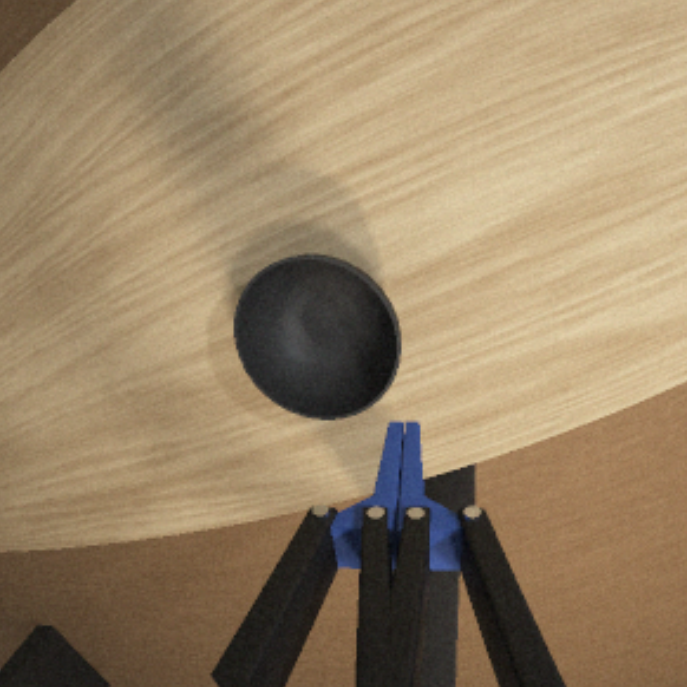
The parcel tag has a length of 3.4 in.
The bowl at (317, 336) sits 18 in from the camera.
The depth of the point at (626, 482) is 47 in.
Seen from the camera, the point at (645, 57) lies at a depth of 12 in.
